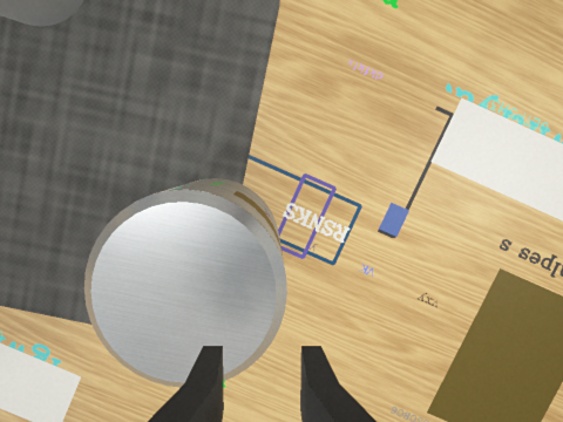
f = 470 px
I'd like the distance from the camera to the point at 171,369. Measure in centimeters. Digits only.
16.8
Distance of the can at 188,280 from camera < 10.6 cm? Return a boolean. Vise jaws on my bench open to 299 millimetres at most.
false
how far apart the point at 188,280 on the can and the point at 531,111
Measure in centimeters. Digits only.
22.2
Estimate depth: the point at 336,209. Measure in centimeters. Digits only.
27.5
